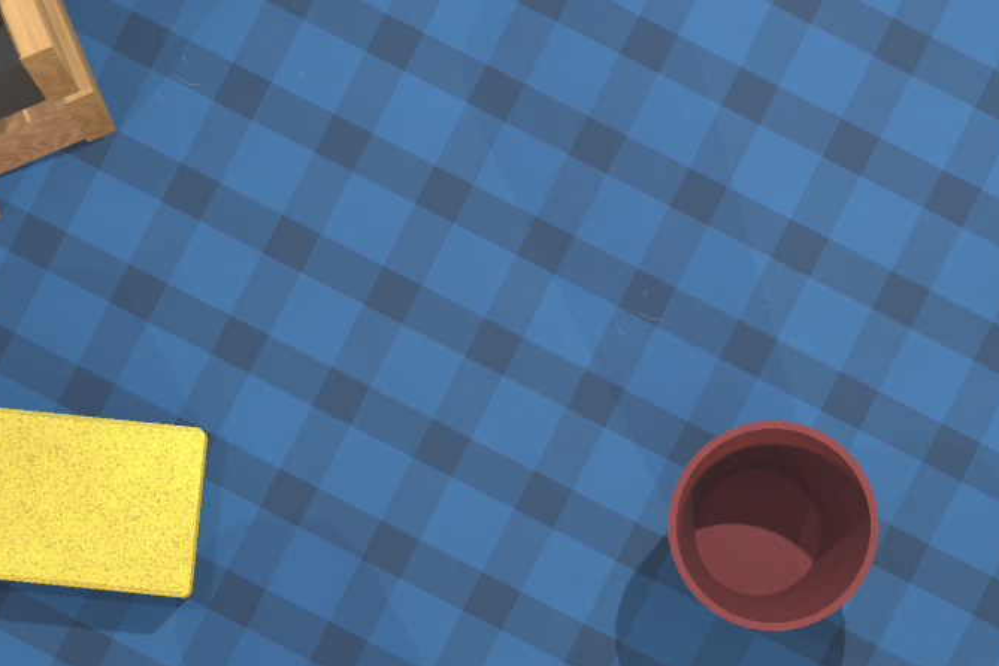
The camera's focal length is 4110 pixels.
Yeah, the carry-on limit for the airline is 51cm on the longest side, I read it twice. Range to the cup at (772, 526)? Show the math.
Physical size ≈ 7.9 cm
Endpoints: (668, 526), (877, 526)
Size in the image = 877 - 668 = 209 px
Depth = focal length × physical size / size in the image = 4110 × 7.9 / 209 = 155.4 cm
